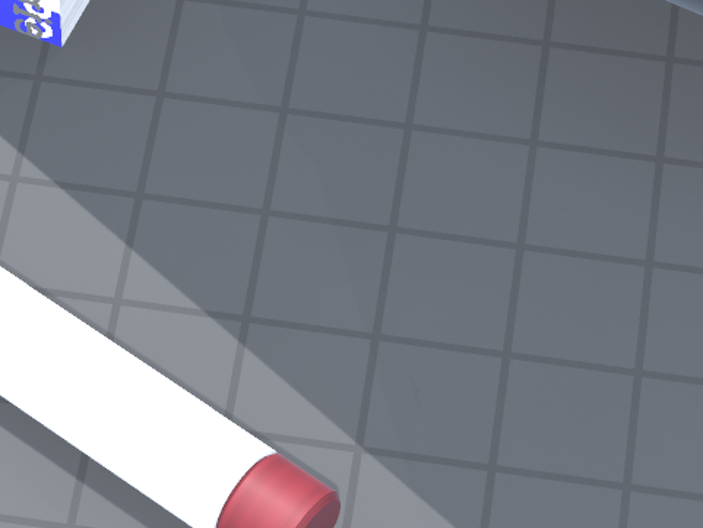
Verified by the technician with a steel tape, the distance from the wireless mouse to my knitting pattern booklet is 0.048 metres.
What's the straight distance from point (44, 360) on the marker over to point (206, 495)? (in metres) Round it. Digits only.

0.04

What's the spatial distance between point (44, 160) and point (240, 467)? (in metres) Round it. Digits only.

0.09

